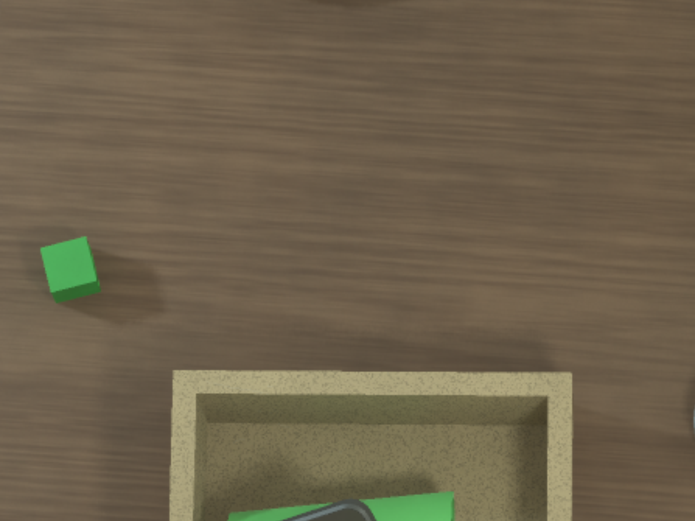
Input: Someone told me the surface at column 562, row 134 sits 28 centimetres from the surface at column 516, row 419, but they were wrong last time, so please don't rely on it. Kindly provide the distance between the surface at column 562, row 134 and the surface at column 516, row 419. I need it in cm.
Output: approximately 16 centimetres
